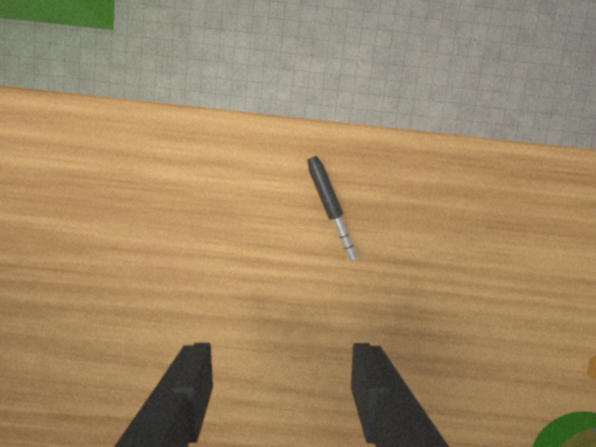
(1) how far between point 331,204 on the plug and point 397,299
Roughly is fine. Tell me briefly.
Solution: Around 3 inches, point to point.
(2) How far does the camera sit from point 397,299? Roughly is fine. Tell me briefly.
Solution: Point 397,299 sits about 9 inches away.
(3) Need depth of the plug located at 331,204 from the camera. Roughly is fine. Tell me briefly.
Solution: That's 8 inches.
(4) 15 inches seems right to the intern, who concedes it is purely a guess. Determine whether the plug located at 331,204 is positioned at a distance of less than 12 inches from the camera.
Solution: Yes
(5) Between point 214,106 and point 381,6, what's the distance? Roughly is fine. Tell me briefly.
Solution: About 24 inches, straight-line.
